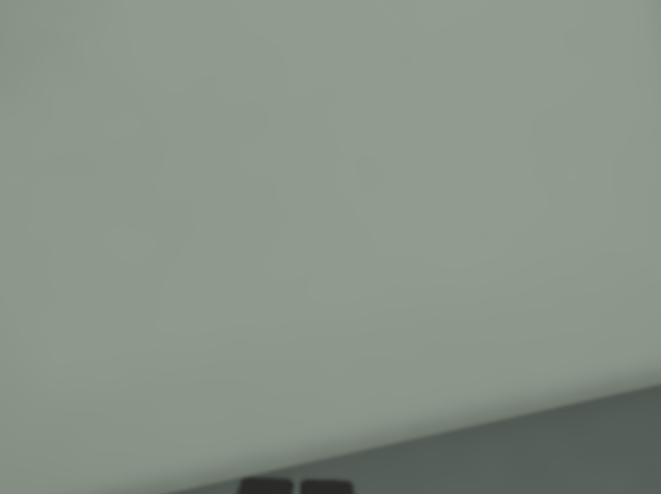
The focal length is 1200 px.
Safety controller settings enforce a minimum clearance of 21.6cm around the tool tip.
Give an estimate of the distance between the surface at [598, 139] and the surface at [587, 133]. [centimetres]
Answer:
0.3 cm
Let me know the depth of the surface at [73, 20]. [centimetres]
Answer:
21.2 cm
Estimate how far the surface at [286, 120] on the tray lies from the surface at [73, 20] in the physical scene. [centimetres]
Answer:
4.4 cm
